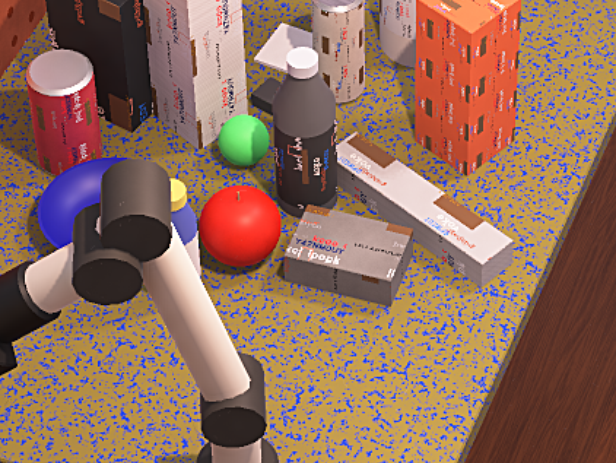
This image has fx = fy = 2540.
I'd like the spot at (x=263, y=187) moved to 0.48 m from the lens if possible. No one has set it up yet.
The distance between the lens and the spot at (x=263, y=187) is 2.54 m.
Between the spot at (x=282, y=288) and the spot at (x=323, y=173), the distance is 0.12 m.
